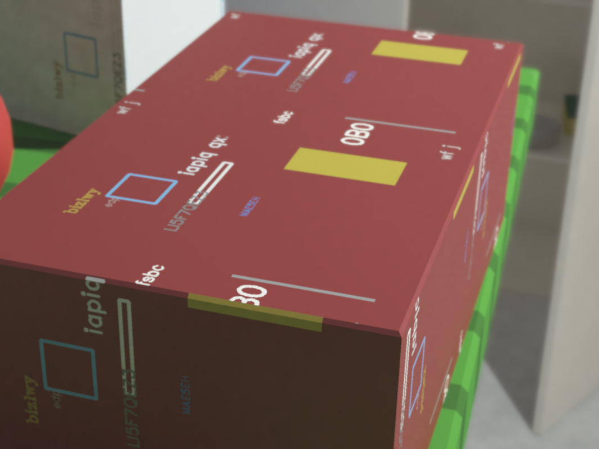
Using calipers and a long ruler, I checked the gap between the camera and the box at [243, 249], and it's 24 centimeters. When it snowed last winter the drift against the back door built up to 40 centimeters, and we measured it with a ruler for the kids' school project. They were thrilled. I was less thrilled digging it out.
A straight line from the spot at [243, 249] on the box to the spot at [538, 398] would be 158.5 centimeters long.
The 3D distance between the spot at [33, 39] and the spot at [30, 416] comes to 22.3 centimeters.
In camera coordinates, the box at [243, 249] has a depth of 24 centimeters.
